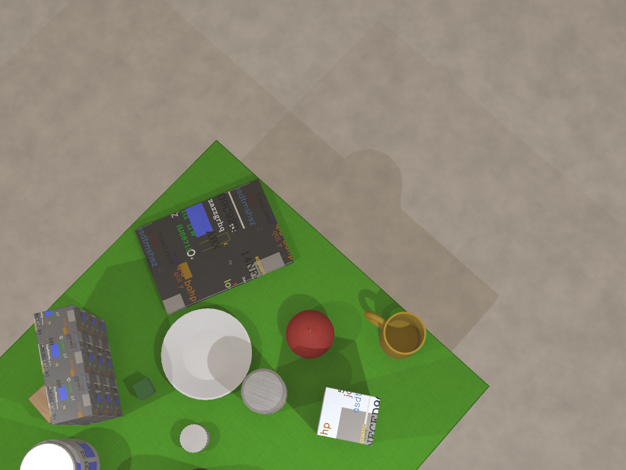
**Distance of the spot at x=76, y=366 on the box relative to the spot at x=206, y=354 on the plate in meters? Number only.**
0.25

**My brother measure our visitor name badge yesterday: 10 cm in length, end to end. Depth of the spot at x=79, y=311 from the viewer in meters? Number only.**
1.27

